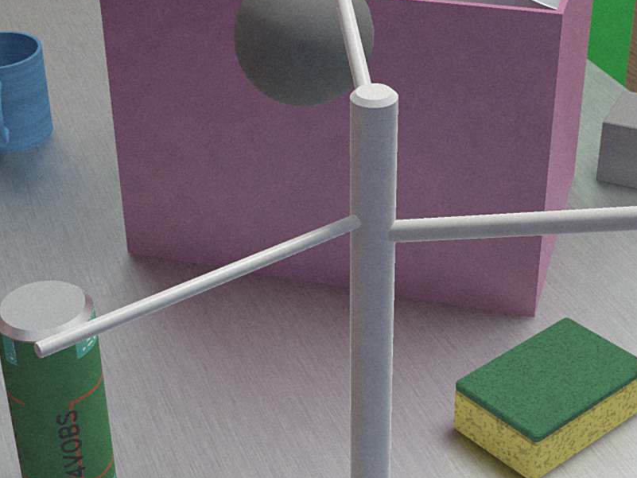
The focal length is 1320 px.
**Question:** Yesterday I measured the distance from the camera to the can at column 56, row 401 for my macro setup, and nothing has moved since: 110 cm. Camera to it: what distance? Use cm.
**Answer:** 110 cm

